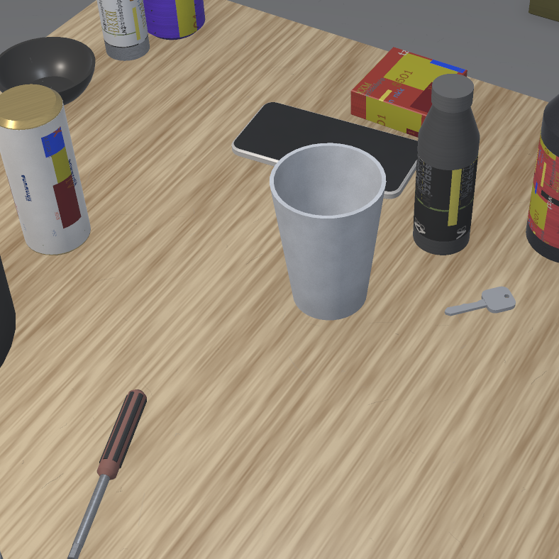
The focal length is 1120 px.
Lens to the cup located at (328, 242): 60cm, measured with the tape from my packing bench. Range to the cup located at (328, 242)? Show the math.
Distance = 60.0 cm (given)
Answer: 60.0 cm
